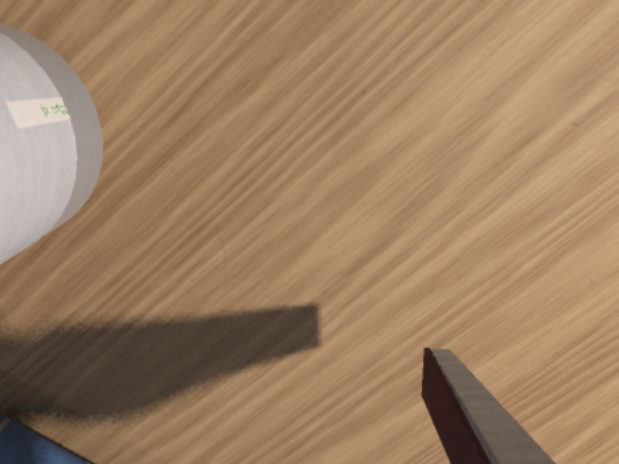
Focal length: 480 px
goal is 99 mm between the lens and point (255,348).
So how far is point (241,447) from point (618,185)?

124 mm

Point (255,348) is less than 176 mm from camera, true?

yes

